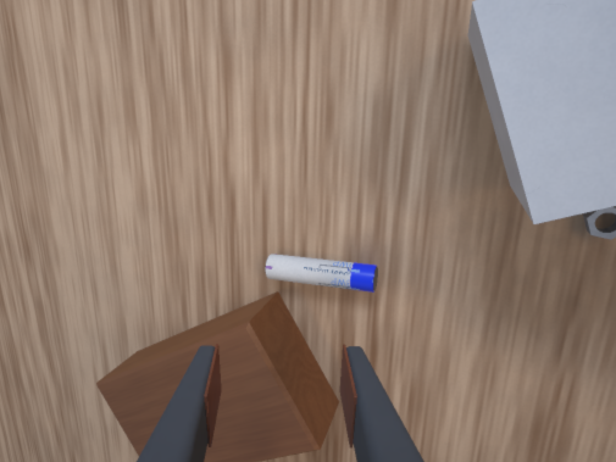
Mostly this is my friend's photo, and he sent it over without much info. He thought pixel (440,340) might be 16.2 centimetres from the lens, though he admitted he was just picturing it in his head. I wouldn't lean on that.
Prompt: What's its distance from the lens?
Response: about 16.9 centimetres

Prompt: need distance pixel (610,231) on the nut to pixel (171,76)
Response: about 16.7 centimetres

